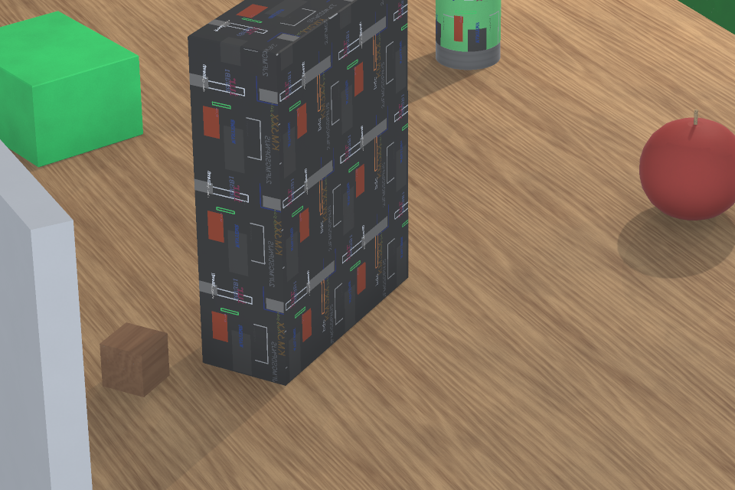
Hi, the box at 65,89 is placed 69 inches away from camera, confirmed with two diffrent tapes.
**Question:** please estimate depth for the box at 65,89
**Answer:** Depth: 69 inches.

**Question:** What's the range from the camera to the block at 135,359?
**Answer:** 58.1 inches from the camera.

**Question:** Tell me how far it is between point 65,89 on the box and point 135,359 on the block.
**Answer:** Straight line: 13.1 inches.

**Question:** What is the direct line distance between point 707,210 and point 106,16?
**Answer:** Straight line: 22.7 inches.

